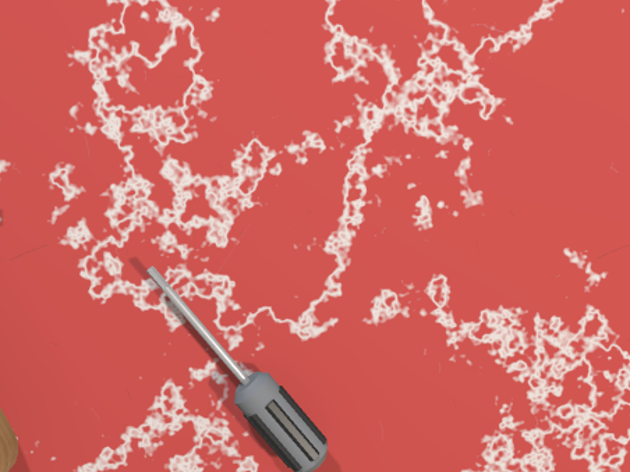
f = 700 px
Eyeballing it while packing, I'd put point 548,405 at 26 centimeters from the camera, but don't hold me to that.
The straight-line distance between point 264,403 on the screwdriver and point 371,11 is 15.9 centimeters.
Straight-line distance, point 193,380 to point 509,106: 17.1 centimeters.
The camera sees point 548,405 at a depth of 30.5 centimeters.
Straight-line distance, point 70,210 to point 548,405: 21.5 centimeters.
